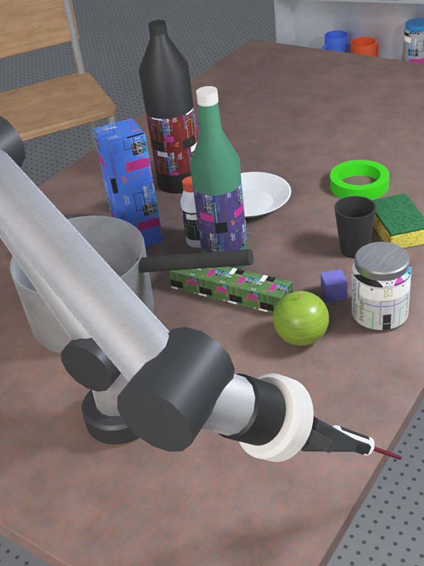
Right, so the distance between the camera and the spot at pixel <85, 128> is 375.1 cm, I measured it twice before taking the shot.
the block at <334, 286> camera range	115.8 cm
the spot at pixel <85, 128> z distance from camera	375.1 cm
